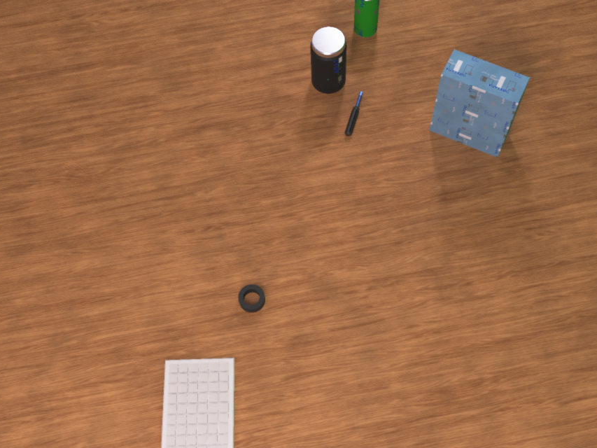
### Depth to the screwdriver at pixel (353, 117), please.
The z-distance from the camera to the screwdriver at pixel (353, 117) is 5.7 feet.

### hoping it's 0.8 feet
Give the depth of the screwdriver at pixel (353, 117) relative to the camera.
The screwdriver at pixel (353, 117) is at a depth of 5.7 feet.

